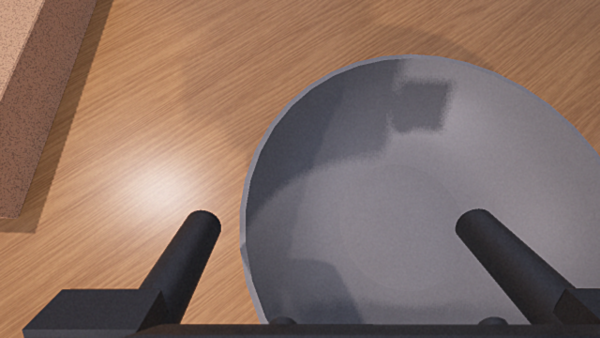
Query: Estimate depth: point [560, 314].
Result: 6.1 cm
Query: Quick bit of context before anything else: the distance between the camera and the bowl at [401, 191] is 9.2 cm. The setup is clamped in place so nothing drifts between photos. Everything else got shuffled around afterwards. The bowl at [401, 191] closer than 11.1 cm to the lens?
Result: yes
